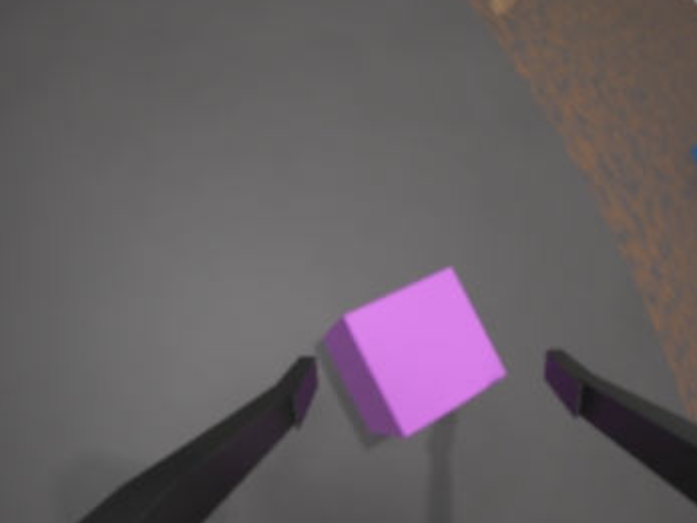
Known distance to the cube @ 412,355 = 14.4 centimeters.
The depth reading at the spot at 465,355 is 14.8 centimeters.
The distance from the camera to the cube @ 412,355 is 14.4 centimeters.
